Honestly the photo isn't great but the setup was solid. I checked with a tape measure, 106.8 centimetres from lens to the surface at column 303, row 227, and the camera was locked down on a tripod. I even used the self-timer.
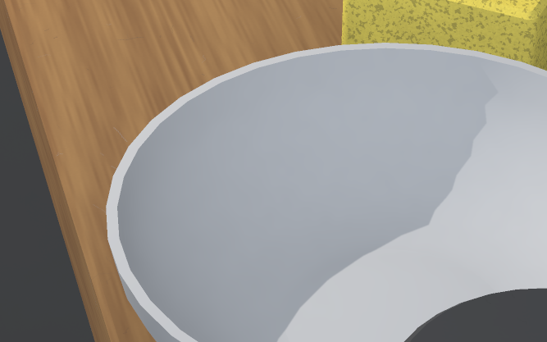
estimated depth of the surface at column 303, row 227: 106.8 centimetres
